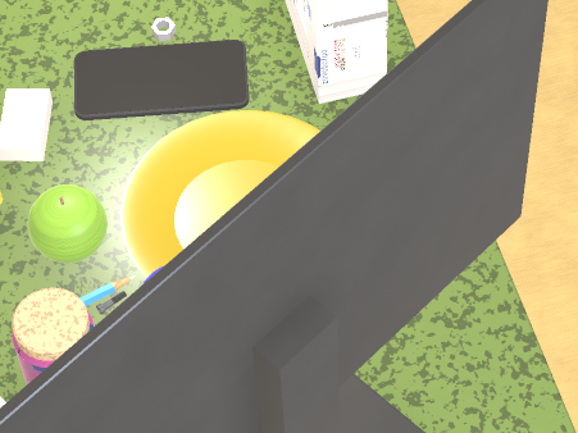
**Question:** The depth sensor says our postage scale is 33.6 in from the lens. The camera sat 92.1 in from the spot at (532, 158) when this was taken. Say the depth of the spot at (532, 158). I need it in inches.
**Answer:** 92.1 in.

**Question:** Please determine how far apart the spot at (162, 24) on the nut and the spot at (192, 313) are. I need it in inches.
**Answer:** Roughly 23 in.

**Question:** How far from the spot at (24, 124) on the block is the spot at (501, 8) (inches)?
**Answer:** Roughly 20.7 in.

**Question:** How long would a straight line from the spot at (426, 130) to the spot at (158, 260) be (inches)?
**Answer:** Roughly 14.7 in.

